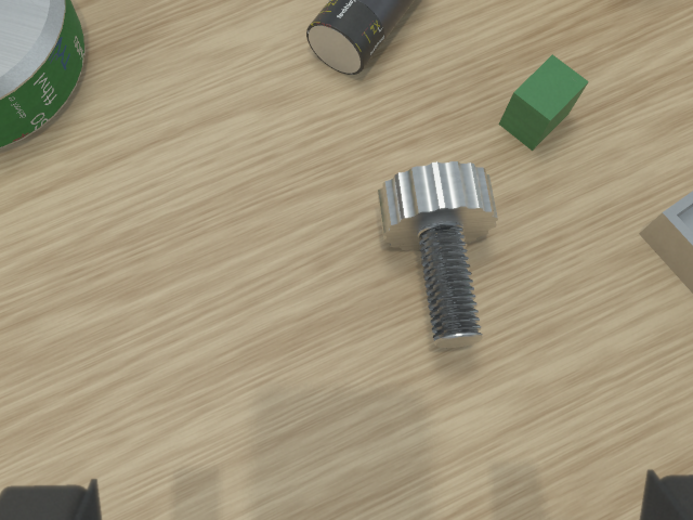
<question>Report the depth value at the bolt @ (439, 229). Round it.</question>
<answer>roughly 0.25 m</answer>
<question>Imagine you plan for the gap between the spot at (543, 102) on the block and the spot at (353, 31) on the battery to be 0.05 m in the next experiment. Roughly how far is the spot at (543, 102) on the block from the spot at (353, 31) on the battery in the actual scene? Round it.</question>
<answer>roughly 0.07 m</answer>
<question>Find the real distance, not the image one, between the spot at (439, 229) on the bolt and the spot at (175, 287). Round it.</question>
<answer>roughly 0.09 m</answer>
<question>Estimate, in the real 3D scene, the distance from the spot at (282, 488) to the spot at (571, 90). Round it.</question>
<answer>roughly 0.17 m</answer>
